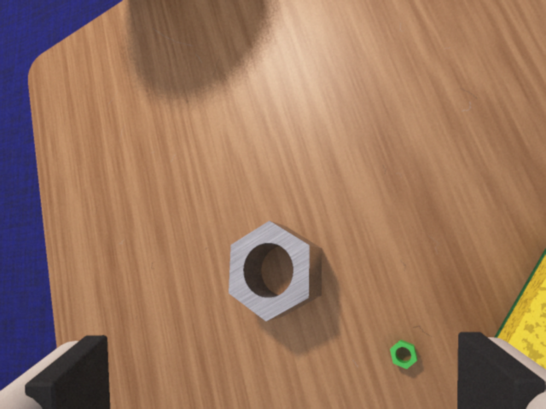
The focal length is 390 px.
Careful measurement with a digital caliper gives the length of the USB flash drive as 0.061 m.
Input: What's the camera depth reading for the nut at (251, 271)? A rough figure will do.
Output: The camera is separated from the nut at (251, 271) by 0.19 m.
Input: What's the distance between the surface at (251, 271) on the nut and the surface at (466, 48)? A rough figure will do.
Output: The segment joining the surface at (251, 271) on the nut and the surface at (466, 48) has a length of 0.14 m.
